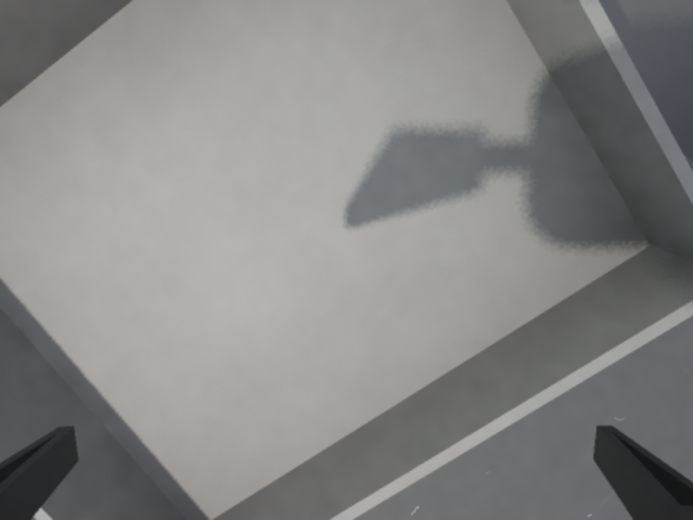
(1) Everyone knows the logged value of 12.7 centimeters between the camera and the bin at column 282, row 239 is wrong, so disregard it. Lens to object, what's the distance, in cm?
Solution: 25.2
